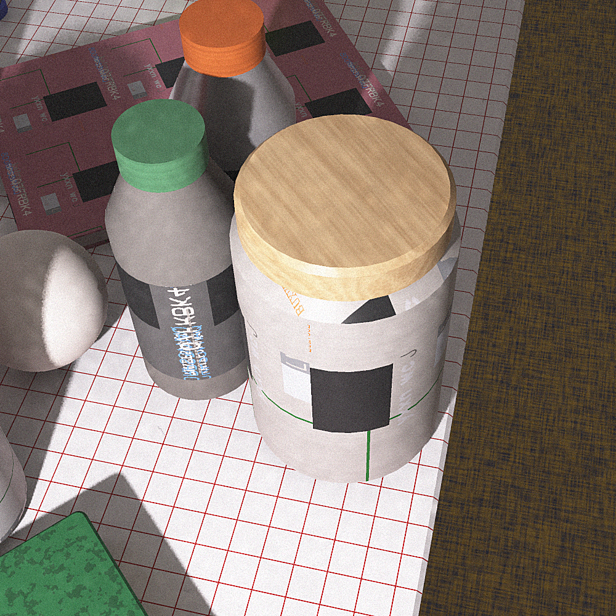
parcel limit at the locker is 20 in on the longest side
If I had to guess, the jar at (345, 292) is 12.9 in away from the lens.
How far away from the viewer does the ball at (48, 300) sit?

15 in

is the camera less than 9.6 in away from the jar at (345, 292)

no

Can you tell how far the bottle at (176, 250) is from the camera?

13.3 in

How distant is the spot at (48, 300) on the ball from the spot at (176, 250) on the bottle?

2.8 in

